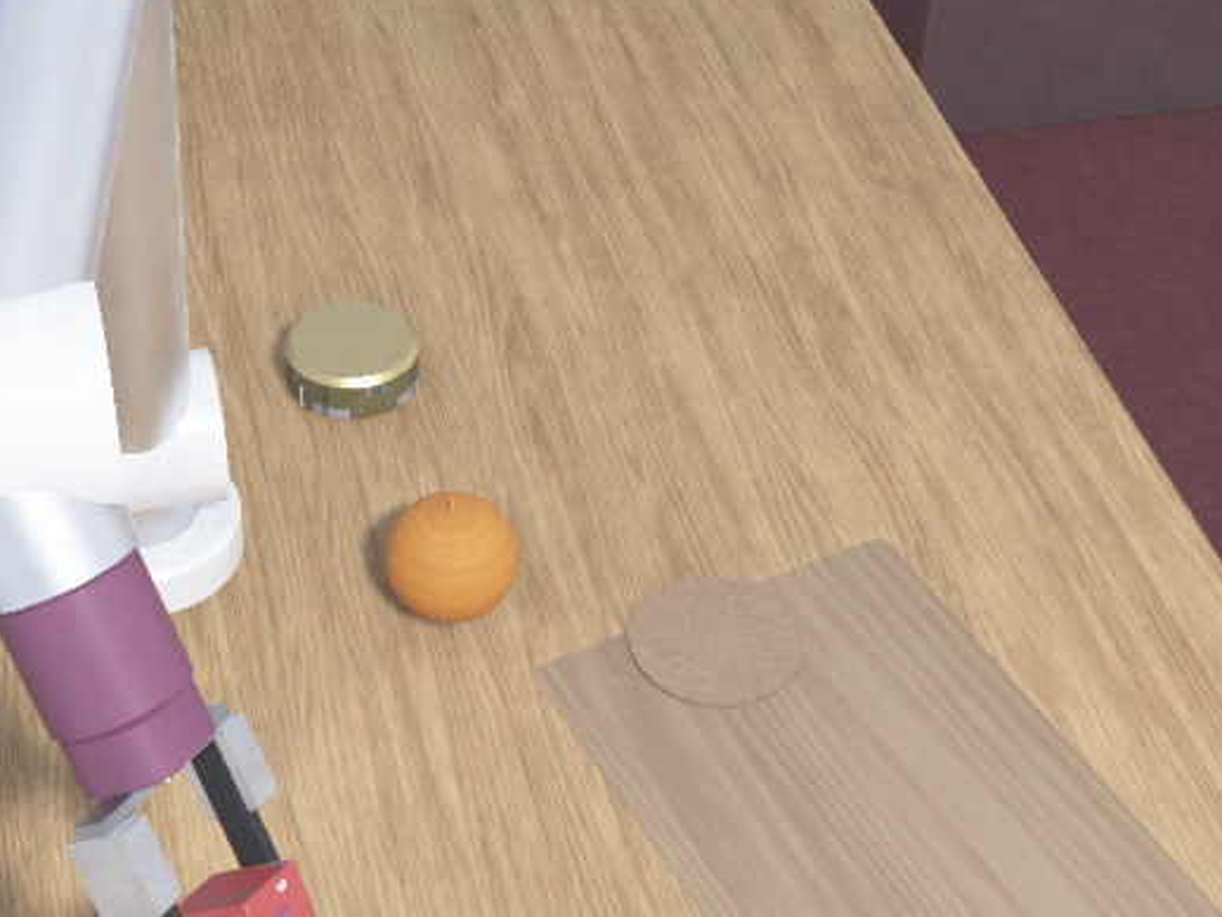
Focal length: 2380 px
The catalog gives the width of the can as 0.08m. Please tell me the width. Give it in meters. It's 0.08m, as stated.
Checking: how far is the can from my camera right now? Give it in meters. Depth: 1.47m.
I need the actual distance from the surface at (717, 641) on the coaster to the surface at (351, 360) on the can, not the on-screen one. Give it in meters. It comes to 0.3m.
